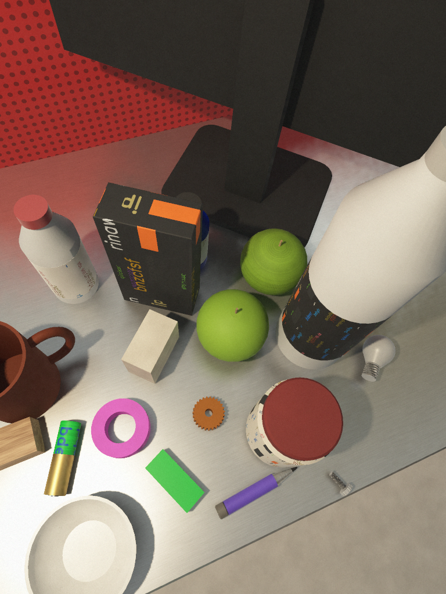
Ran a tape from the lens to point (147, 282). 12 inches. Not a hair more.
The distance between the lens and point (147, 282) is 12 inches.
